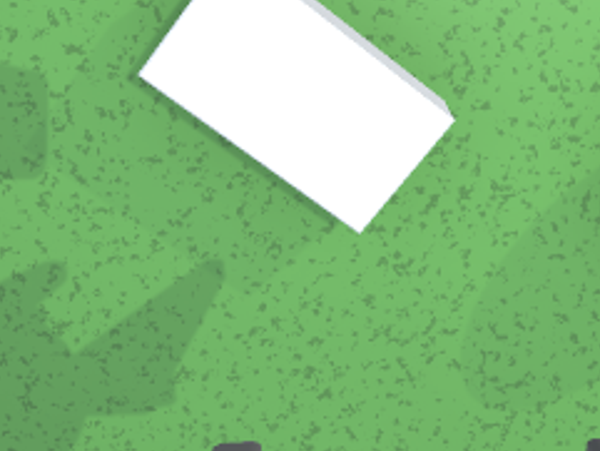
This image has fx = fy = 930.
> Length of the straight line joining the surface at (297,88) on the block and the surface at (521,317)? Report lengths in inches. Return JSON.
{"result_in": 5.5}
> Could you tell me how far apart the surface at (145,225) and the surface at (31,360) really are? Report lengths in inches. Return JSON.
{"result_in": 3}
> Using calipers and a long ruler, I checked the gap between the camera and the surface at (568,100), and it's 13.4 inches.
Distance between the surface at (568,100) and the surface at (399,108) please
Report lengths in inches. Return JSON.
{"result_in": 2.9}
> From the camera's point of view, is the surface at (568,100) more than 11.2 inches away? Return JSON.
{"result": true}
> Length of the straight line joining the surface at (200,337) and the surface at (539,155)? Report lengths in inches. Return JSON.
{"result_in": 6}
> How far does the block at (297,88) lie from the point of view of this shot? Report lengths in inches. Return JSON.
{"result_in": 12.2}
